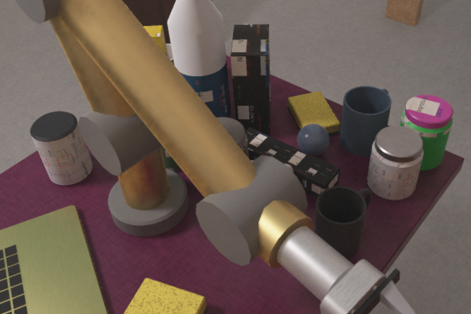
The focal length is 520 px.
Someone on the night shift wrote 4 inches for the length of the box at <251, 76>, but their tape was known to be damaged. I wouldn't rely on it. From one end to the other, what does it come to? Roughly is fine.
7 inches
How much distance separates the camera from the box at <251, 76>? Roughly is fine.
34 inches
